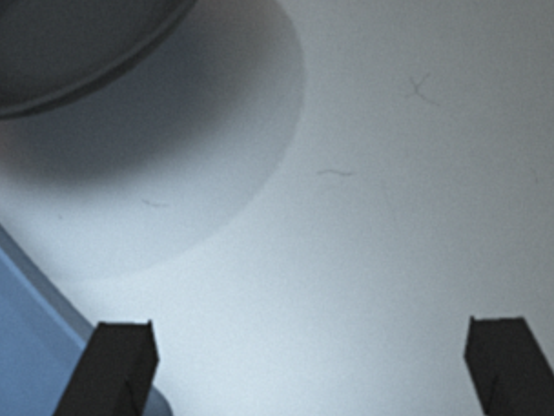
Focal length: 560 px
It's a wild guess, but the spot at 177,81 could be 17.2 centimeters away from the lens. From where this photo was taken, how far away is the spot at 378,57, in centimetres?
around 22.5 centimeters
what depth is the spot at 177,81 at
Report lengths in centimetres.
around 22.8 centimeters
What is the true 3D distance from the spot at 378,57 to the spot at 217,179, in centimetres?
around 8.5 centimeters
